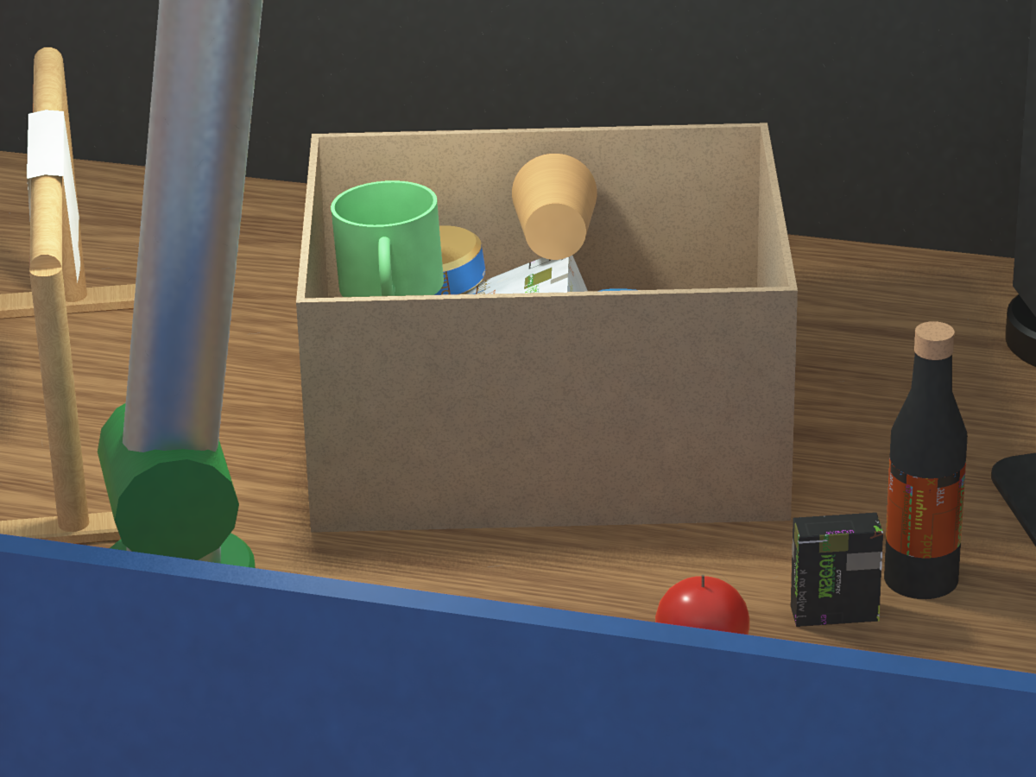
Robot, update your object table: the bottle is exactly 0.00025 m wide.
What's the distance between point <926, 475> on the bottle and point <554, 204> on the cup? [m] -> Just about 0.43 m.
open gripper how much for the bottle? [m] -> About 0.06 m, going by the photo. Is 0.00025 m a typo?
